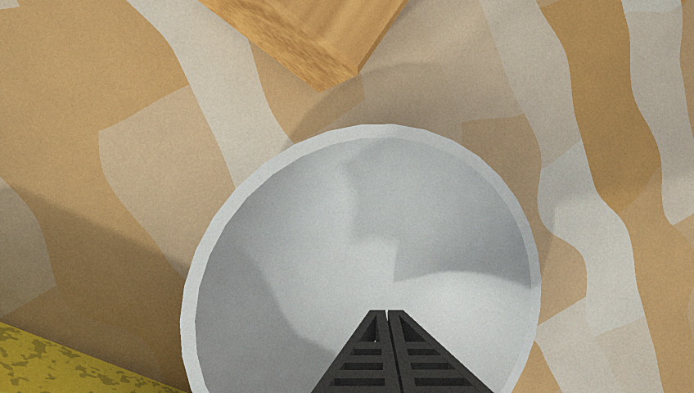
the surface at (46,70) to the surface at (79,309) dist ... 0.06m
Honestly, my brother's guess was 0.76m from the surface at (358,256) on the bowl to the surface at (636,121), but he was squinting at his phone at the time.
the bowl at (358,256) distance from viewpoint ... 0.13m
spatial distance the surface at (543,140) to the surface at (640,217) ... 0.05m
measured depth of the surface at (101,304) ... 0.12m
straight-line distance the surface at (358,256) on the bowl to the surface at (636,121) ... 0.1m
